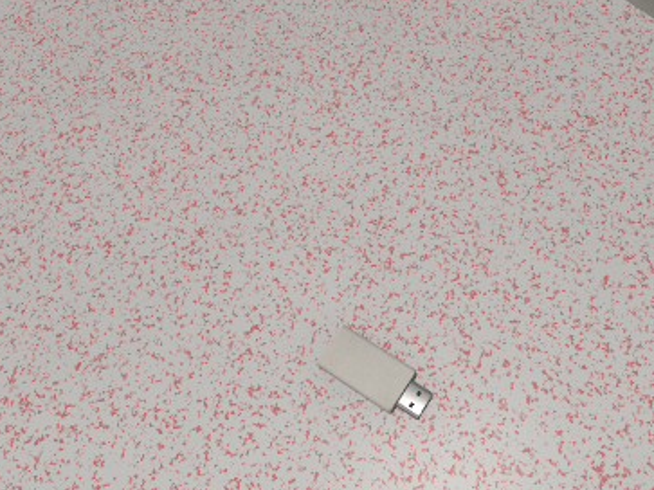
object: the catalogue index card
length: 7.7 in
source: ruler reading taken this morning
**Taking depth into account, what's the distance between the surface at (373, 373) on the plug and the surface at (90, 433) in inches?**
Between the surface at (373, 373) on the plug and the surface at (90, 433), the distance is 3.2 in.

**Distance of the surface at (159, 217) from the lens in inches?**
The depth at the surface at (159, 217) is 8.2 in.

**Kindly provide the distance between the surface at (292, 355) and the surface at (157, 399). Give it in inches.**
The surface at (292, 355) and the surface at (157, 399) are 1.6 in apart.

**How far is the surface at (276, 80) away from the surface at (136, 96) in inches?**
The segment joining the surface at (276, 80) and the surface at (136, 96) has a length of 2 in.

